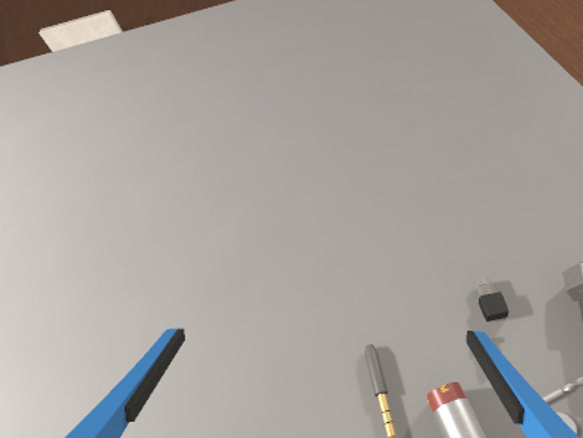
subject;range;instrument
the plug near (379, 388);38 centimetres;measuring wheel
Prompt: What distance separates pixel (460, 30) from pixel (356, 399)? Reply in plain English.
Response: I get 58.4 centimetres.

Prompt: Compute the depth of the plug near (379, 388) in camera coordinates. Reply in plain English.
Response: The stated value is 38 centimetres.

